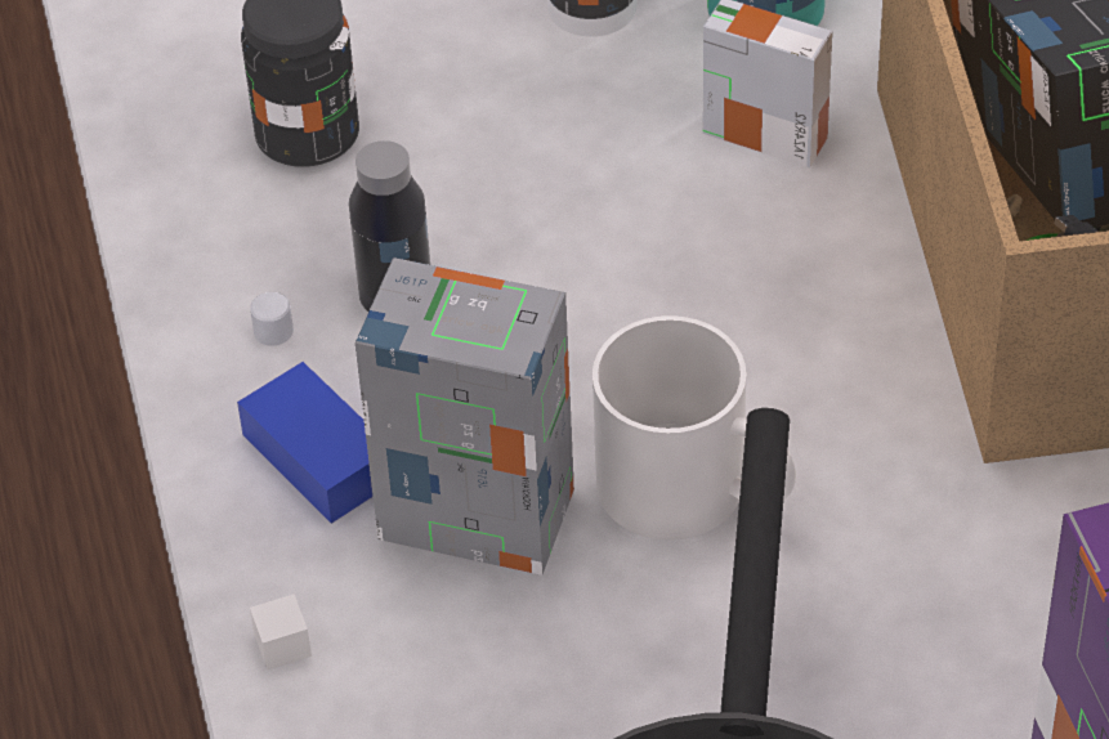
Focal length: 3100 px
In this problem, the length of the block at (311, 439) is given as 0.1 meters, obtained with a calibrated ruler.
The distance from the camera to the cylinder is 2 meters.
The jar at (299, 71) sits 2 meters from the camera.
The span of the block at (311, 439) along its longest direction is 0.1 meters.
